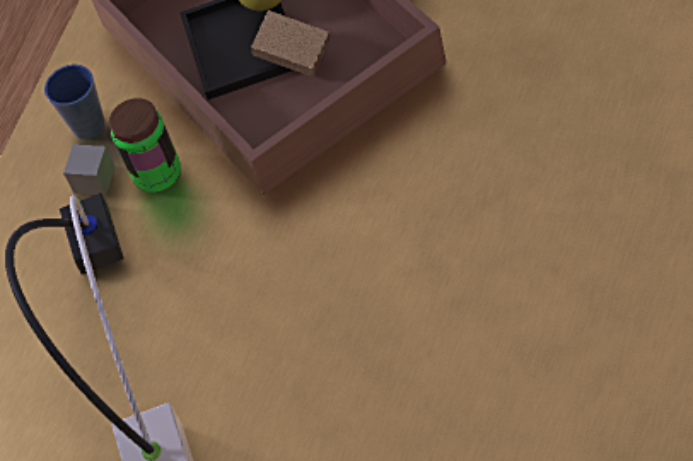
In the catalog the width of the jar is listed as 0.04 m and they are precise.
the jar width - 0.04 m
